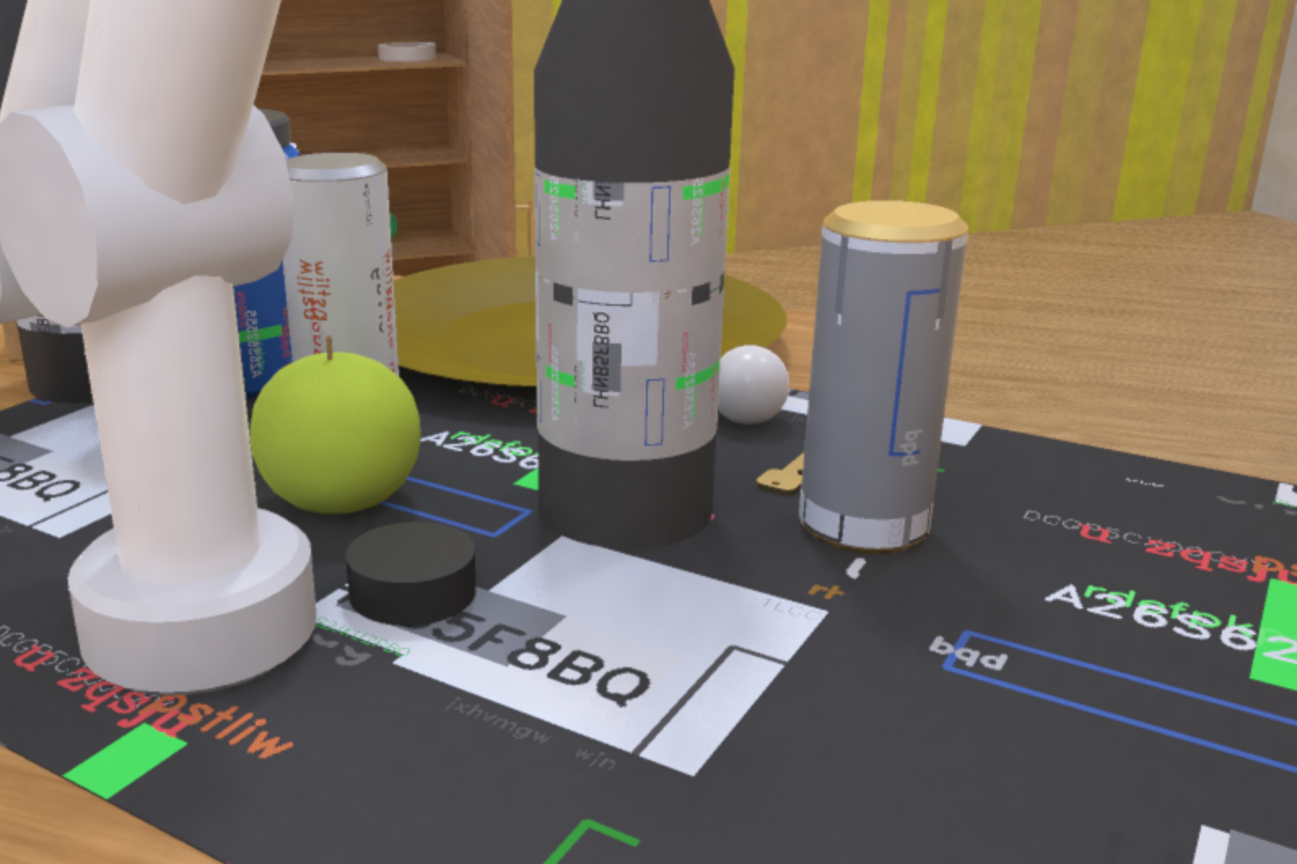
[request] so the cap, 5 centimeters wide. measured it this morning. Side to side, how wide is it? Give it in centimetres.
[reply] It's 5 centimeters.
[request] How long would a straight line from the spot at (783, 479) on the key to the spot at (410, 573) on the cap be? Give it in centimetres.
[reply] Straight line: 21 centimeters.
